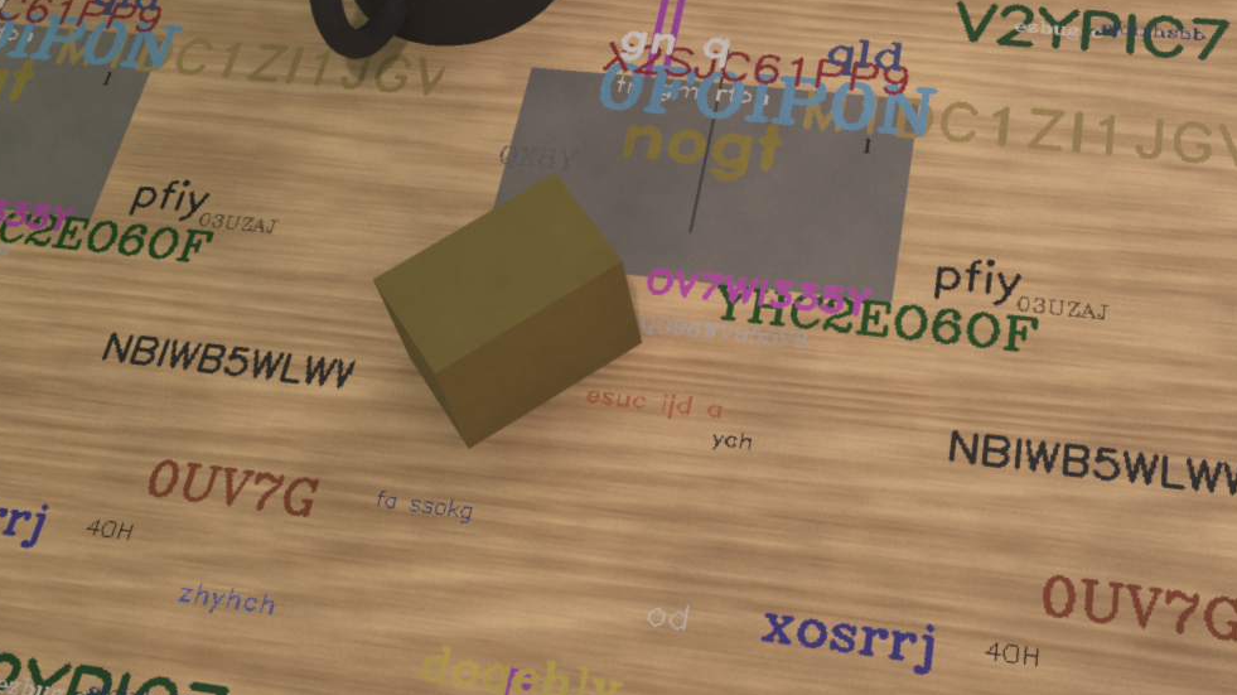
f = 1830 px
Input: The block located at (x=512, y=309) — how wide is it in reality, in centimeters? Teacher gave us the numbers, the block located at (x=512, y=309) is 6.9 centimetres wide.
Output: 6.9 centimetres
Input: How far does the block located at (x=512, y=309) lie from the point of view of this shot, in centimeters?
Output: That's 55.4 centimetres.
